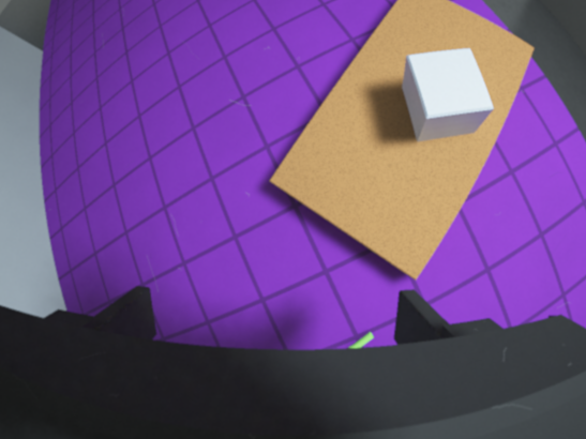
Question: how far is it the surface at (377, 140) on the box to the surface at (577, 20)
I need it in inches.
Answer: 47

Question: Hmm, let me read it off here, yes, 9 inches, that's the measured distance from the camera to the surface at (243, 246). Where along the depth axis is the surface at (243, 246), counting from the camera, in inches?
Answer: 9

